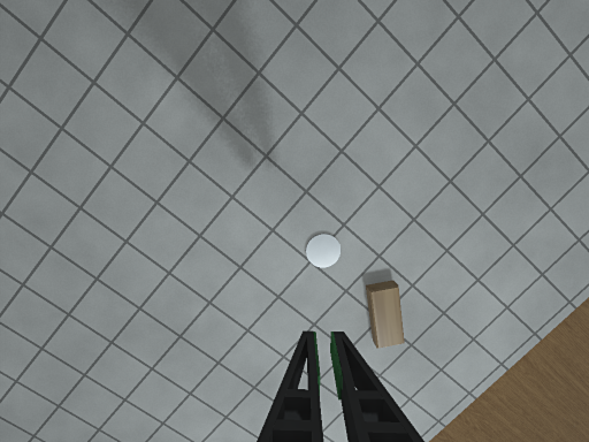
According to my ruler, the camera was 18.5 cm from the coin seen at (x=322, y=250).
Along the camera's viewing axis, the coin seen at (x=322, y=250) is 18.5 cm out.
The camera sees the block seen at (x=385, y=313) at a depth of 18.7 cm.
